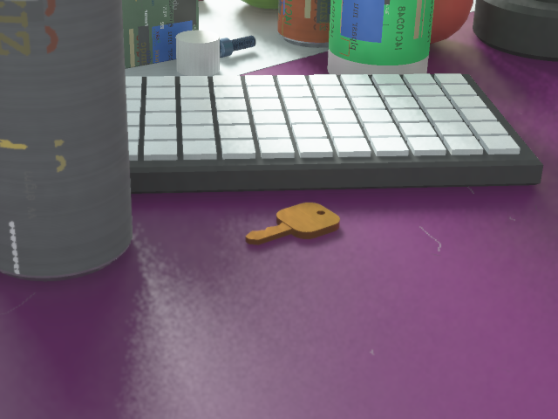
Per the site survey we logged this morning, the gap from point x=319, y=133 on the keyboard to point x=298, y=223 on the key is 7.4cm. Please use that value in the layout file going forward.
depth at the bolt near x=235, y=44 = 65.1cm.
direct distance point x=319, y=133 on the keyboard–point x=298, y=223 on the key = 7.4cm.
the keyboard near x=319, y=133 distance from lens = 49.6cm.
